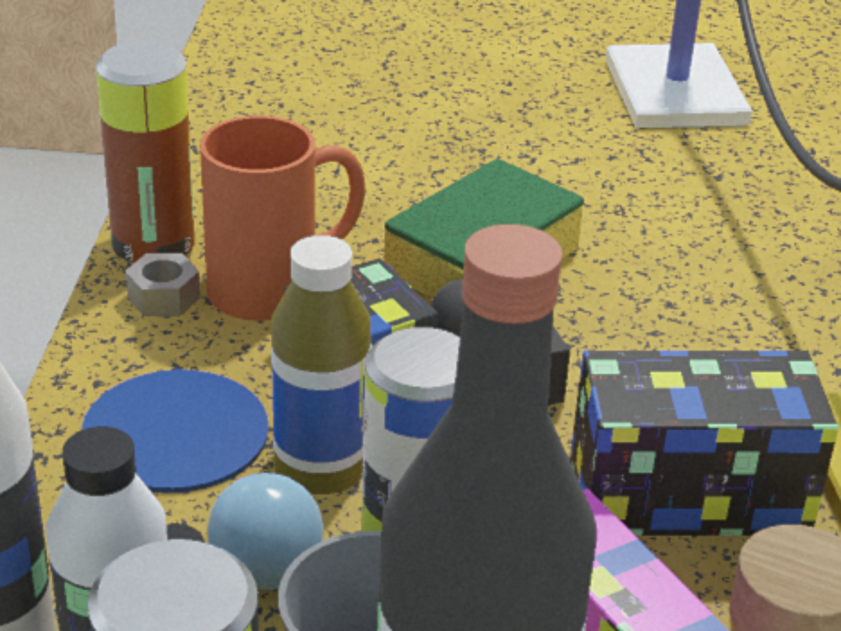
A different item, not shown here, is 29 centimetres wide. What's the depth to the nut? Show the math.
True size ≈ 4.3 cm
Edge pixels: (126, 284), (198, 284)
Apparent size = 198 − 126 = 72 px
Focal length ≈ 1650 px
Distance from the camera = focal length × true size ÷ apparent size = 1650 × 4.3 ÷ 72 = 98.5 cm
